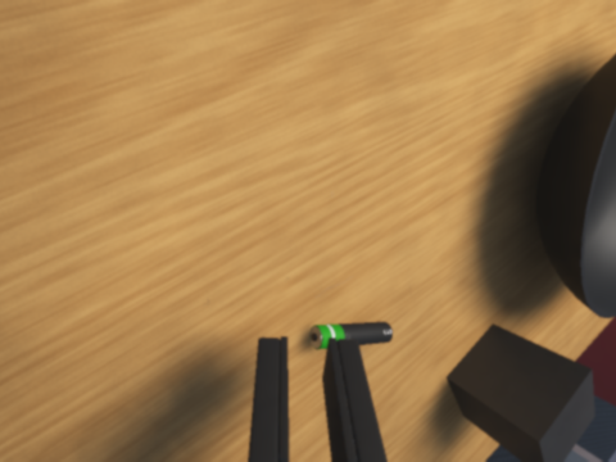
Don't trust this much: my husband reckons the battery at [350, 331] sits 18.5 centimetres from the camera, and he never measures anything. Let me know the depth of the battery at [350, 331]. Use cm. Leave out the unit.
14.3
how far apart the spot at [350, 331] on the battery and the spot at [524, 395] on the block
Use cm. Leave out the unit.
12.3
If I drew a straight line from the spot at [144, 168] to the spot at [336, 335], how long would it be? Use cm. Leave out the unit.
10.3
